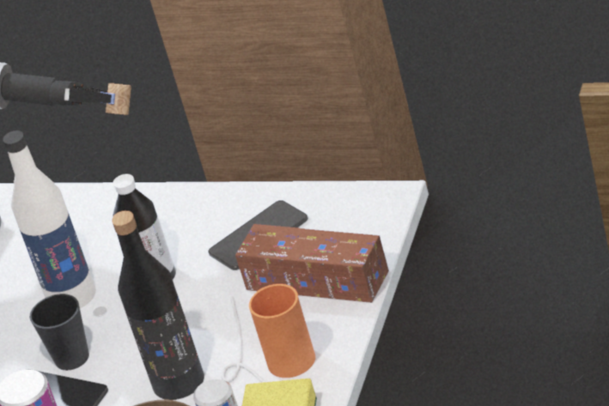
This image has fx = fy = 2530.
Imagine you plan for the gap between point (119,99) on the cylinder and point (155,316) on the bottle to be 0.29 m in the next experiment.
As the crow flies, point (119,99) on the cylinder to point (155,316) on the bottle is 0.38 m.
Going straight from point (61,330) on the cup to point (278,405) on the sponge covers 0.36 m.
